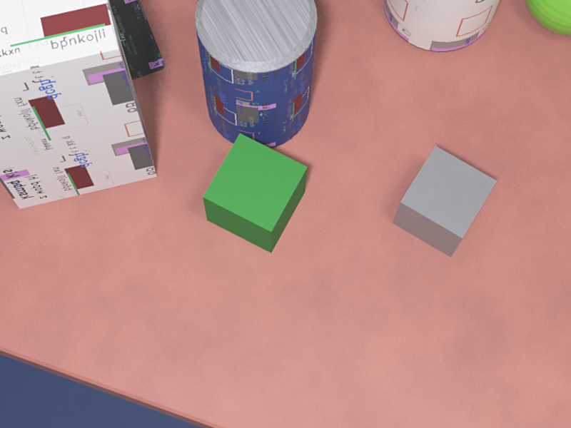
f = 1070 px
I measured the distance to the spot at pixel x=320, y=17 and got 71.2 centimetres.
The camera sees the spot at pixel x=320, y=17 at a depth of 71.2 centimetres.
